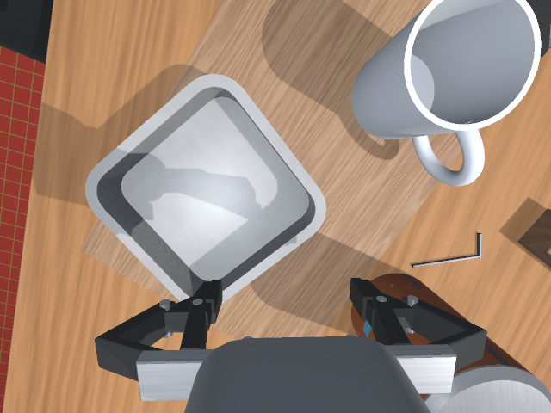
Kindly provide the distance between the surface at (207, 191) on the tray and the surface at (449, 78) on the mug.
193 mm.
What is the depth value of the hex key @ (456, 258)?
228 mm.
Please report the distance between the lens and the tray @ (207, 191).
209 mm.
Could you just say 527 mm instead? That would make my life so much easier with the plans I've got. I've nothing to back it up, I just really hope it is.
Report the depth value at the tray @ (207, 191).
209 mm.
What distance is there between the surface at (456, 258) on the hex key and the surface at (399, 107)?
160 mm.
